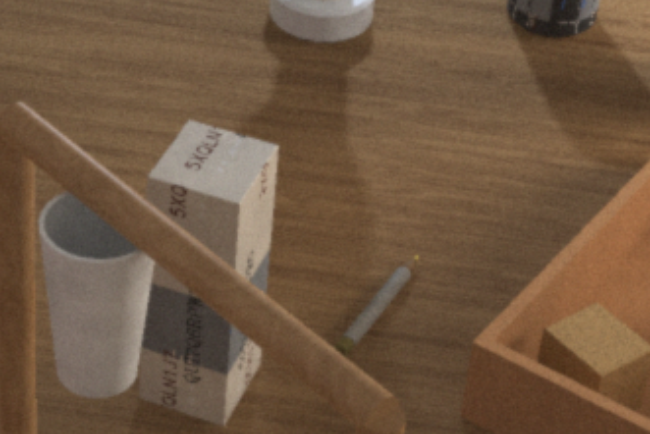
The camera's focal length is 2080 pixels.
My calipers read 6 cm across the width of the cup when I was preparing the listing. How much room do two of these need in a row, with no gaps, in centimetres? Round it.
It works out to 12 cm.
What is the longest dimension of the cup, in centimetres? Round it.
11 cm end to end.
